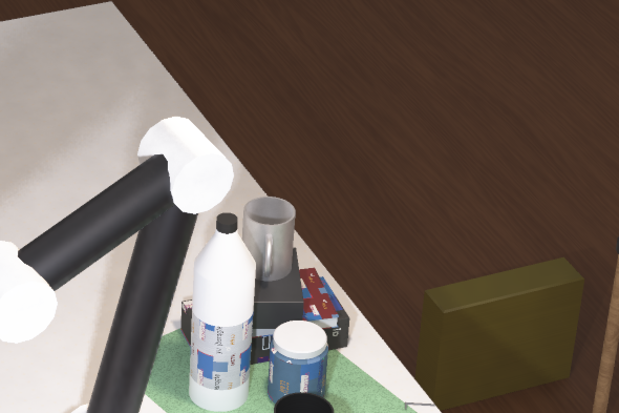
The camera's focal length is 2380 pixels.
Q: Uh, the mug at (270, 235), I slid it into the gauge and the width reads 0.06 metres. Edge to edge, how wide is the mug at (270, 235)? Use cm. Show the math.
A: True span = 6.0 cm, as given
No estimate is needed, so the answer is 6.0 cm.
